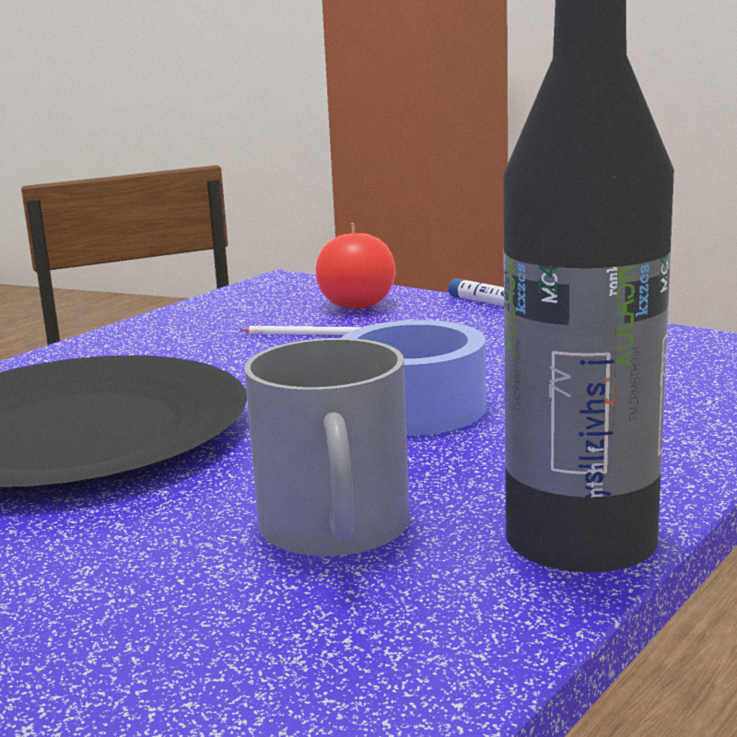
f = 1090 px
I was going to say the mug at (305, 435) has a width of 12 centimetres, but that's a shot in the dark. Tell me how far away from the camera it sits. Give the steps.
Real span ≈ 7.9 cm
Opposite edges: (252, 453), (406, 440)
Span in pixels = sqrt((406 - 252)^2 + (453 - 440)^2) = 155 px
Depth = focal length * real span / span in pixels = 1090 * 7.9 / 155 = 55.6 cm
